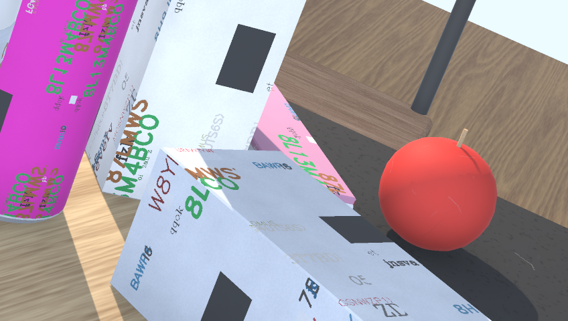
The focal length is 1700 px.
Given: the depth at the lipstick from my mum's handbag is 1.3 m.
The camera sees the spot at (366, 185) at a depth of 0.98 m.
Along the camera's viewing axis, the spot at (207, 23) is 0.81 m out.
